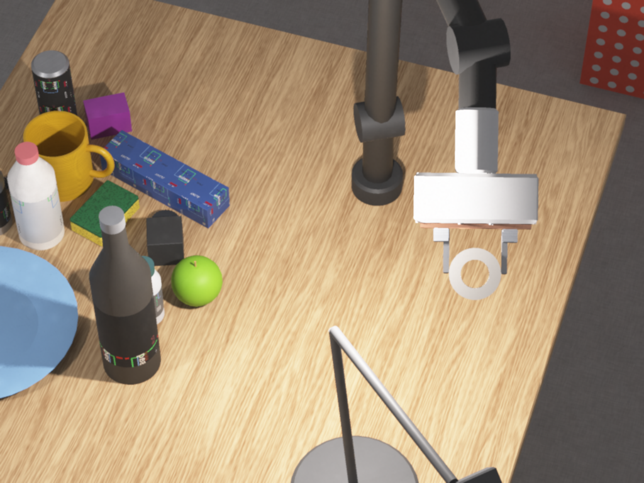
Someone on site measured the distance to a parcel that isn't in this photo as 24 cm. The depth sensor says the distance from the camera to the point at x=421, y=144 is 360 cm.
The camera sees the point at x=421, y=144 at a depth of 360 cm.
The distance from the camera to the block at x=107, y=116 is 357 cm.
